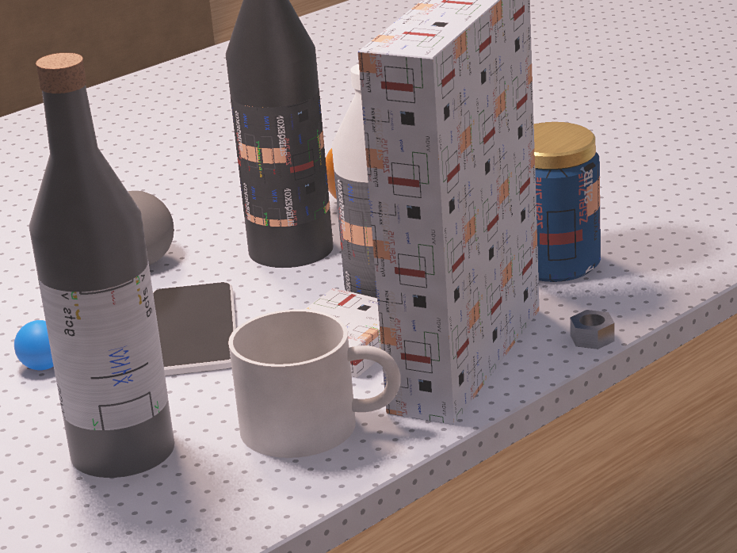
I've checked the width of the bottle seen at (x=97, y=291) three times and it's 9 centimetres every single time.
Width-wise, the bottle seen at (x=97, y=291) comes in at 9 centimetres.
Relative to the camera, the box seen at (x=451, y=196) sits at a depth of 154 centimetres.
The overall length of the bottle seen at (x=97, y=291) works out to 37 centimetres.
